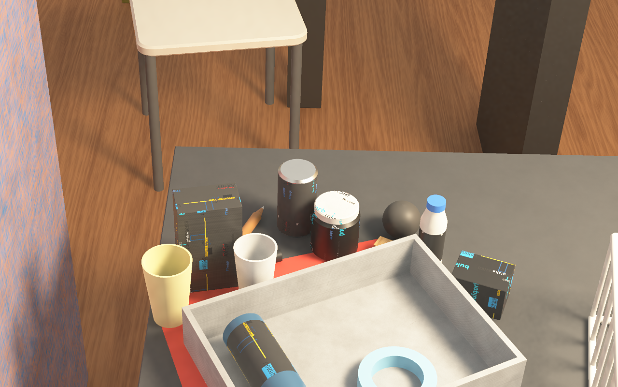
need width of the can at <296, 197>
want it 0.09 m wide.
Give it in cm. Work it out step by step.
Depth ≈ 175.8 cm
Opposite edges: (277, 197), (316, 198)
Span in pixels = sqrt((316 - 277)^2 + (198 - 197)^2) = 39 px
Focal length ≈ 1060 px
Actual span = depth * span in pixels / focal length = 175.8 * 39 / 1060 = 6.5 cm
